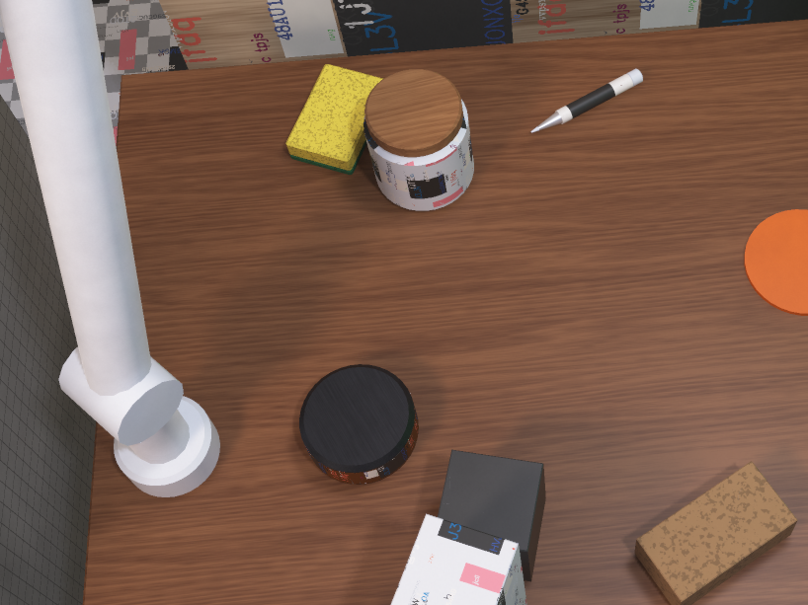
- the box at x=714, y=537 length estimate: 11 cm
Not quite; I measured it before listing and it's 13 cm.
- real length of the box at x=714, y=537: 13 cm
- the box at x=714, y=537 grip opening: 7 cm
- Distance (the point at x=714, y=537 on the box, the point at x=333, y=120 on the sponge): 57 cm
